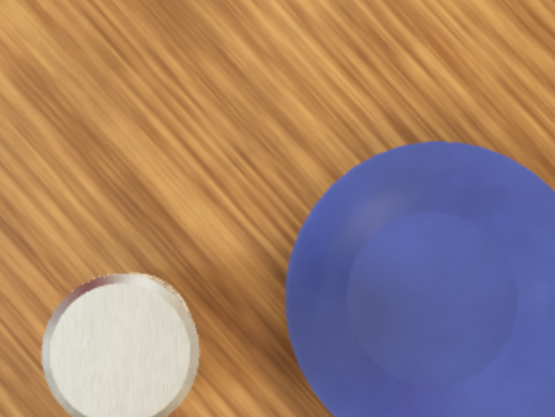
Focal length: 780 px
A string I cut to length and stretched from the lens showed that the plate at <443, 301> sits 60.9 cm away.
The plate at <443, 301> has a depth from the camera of 60.9 cm.
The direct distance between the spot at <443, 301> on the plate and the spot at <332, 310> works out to 8.7 cm.
